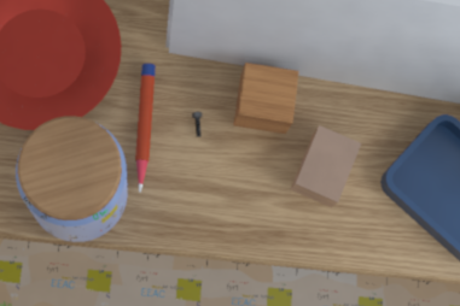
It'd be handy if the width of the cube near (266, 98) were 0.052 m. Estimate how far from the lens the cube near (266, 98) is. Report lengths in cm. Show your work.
True size ≈ 4.7 cm
Edge pixels: (238, 94), (293, 102)
Apparent size = √((293 − 238)² + (102 − 94)²) = 56 px
Focal length ≈ 1040 px
Distance = focal length × true size / apparent size = 1040 × 4.7 / 56 = 87.3 cm
